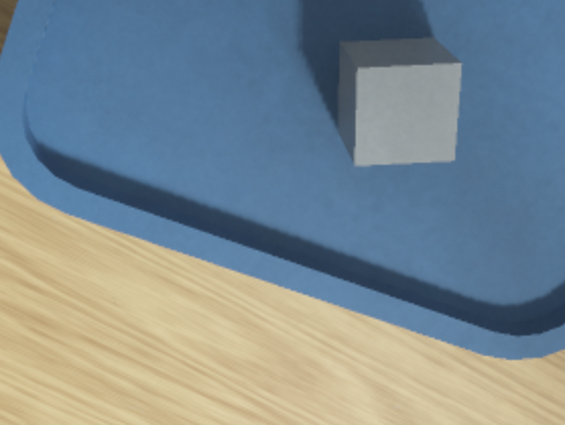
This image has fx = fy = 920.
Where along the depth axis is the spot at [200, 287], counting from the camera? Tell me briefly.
The camera depth at the spot at [200, 287] is 256 millimeters.
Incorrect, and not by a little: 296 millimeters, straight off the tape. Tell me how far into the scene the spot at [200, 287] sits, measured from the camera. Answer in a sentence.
The distance between the lens and the spot at [200, 287] is 296 millimeters.
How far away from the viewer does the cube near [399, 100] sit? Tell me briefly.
The cube near [399, 100] sits 244 millimeters from the camera.
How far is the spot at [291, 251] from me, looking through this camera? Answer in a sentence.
The distance from the camera to the spot at [291, 251] is 290 millimeters.
